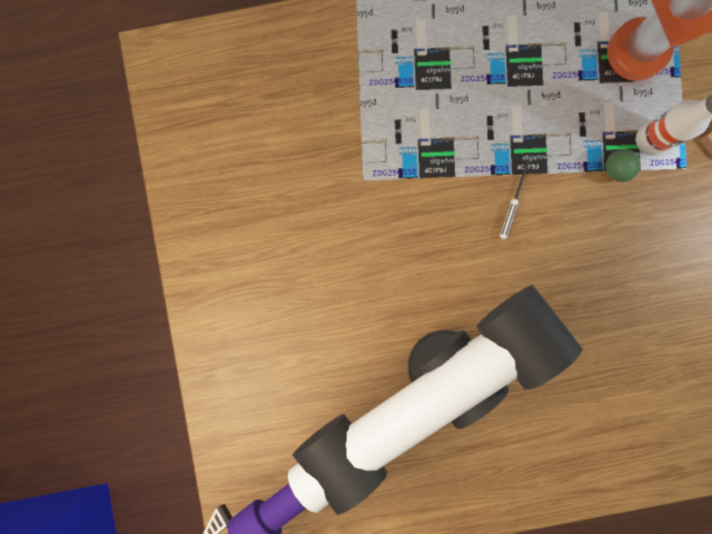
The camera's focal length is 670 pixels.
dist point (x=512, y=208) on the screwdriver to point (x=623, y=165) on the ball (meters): 0.198
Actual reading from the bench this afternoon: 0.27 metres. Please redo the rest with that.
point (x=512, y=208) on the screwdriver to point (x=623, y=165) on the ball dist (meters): 0.27
